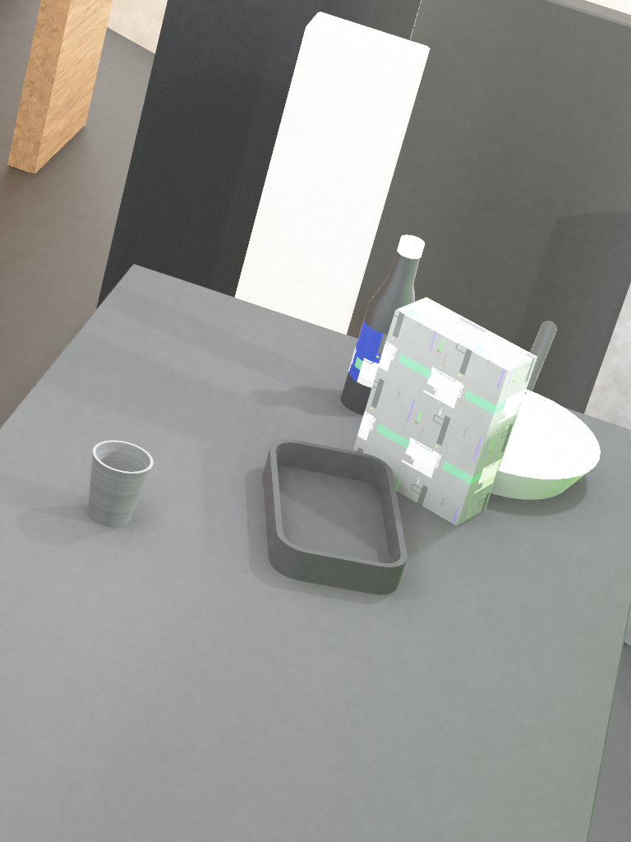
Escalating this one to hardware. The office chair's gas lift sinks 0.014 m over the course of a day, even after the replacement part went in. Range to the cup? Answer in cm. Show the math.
True span ≈ 9.3 cm
Endpoints: (95, 521), (129, 442)
Apparent span = sqrt((129 - 95)^2 + (521 - 442)^2) = 86 px
Focal length ≈ 2210 px
Depth = focal length * true span / apparent span = 2210 * 9.3 / 86 = 239.0 cm
